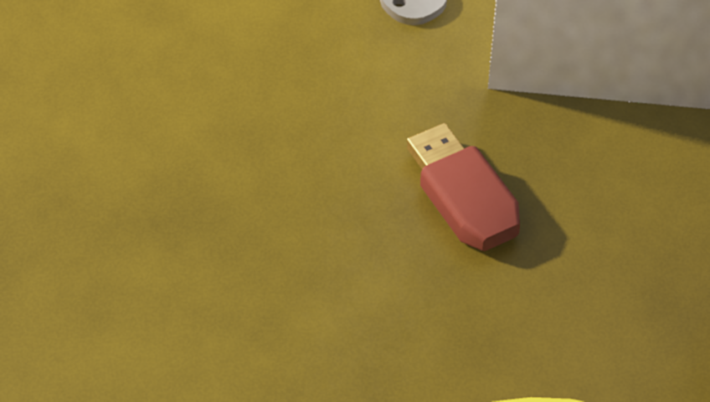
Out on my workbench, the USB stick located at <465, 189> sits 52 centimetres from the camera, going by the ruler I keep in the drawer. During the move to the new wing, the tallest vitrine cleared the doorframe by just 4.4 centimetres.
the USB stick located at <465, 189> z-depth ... 52 centimetres
